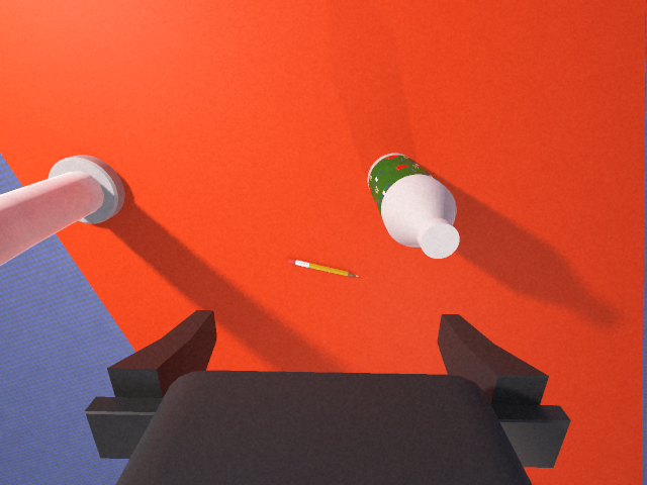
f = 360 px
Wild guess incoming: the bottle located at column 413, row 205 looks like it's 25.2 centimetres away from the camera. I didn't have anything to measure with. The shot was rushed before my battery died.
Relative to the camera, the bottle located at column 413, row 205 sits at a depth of 30.9 centimetres.
